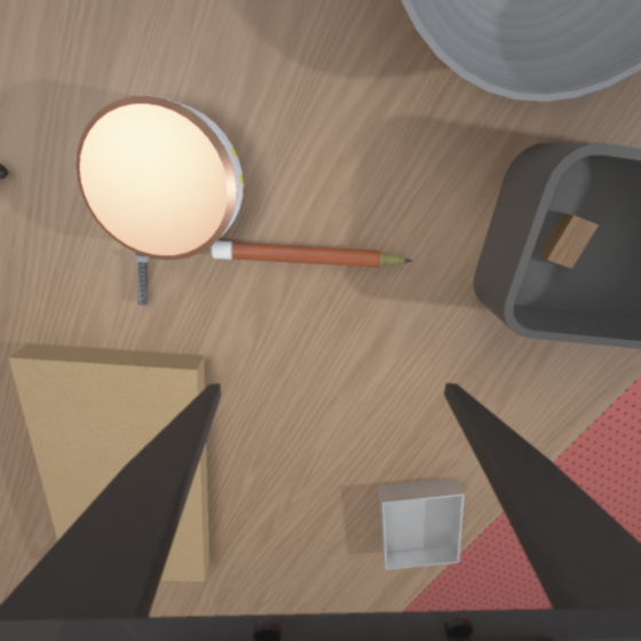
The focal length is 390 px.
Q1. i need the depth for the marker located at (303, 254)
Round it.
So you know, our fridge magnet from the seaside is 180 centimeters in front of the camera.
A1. Close to 25 centimeters.

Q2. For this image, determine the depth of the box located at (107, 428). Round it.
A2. 29 centimeters or so.

